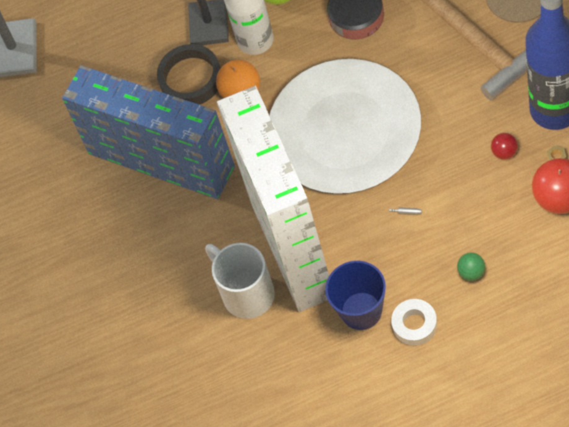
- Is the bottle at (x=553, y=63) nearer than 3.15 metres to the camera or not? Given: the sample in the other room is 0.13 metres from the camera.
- Yes.
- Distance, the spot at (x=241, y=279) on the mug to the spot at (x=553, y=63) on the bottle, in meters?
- 0.54 metres.
